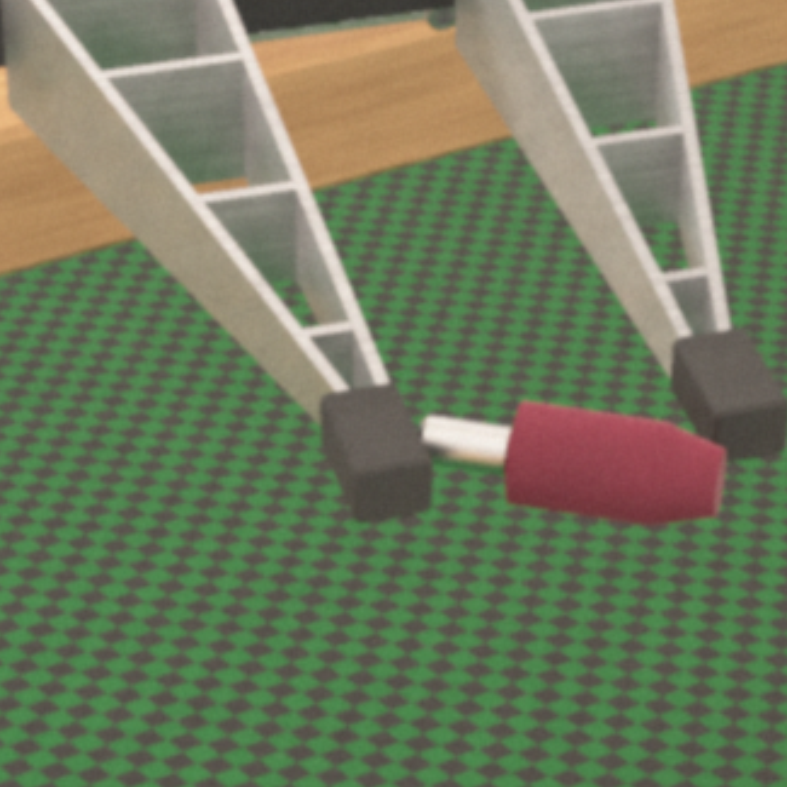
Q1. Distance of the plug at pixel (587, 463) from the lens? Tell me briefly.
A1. About 16.5 inches from the camera.

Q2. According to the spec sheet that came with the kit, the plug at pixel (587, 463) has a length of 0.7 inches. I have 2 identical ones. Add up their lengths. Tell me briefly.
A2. That would be 1.4 inches.

